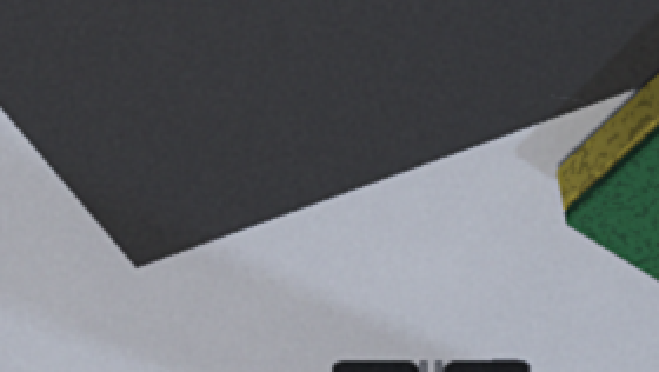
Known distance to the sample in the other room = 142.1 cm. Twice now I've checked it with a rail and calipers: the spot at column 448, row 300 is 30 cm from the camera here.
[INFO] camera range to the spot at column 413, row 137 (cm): 26.4
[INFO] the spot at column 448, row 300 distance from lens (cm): 30
